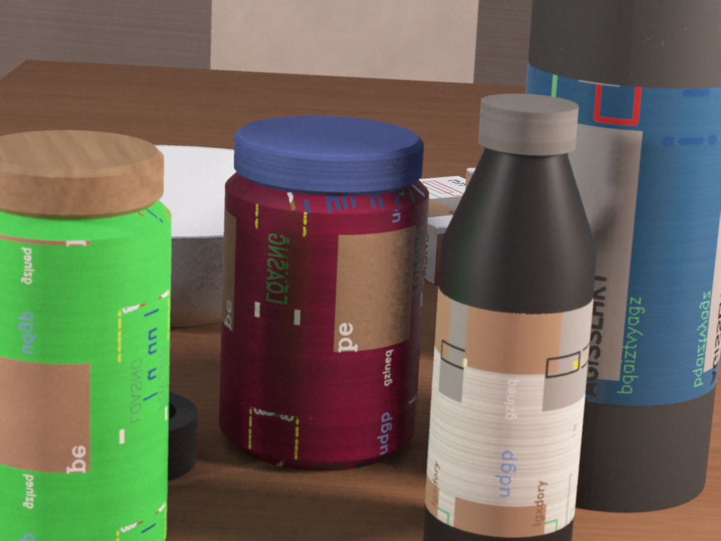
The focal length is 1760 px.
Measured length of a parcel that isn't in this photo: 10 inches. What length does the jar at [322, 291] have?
5.2 inches
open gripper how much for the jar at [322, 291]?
2.8 inches
